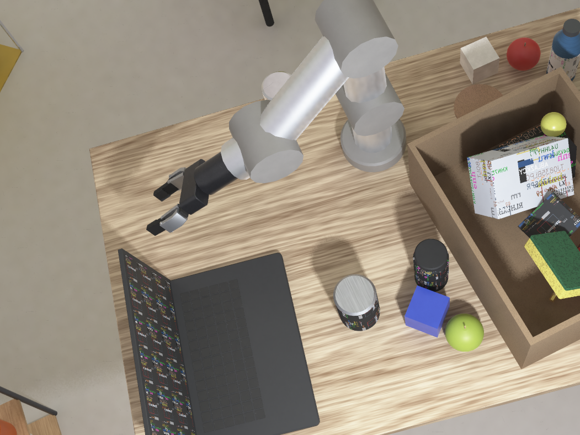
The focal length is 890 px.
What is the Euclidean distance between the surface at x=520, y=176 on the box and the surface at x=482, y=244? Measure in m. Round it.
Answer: 0.2
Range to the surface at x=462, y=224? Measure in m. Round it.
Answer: 1.5
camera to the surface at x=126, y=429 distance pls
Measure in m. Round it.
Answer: 2.5
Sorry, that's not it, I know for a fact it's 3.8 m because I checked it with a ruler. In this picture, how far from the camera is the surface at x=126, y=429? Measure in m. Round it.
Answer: 3.8
